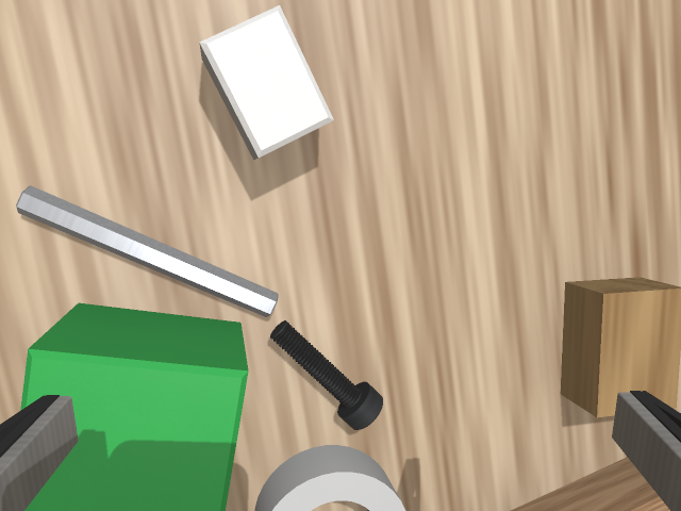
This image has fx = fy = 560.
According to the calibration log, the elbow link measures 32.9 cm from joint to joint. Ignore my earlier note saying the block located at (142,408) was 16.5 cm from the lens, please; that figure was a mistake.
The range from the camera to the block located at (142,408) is 13.6 cm.
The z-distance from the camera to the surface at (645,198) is 21.6 cm.
